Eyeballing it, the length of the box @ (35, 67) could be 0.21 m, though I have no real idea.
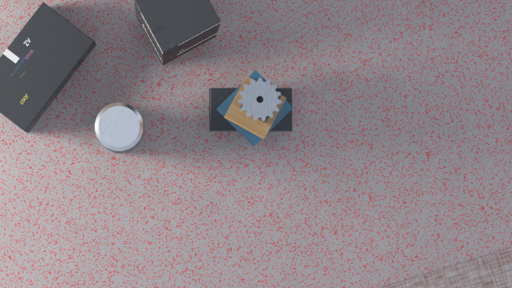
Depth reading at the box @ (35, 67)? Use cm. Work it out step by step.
Real span: about 12.7 cm
Edges: (1, 112), (69, 23)
Span in the image = sqrt((69 - 1)^2 + (112 - 23)^2) = 112 px
Focal length: about 2090 px
Distance = focal length * real span / span in the image = 2090 * 12.7 / 112 = 237.0 cm
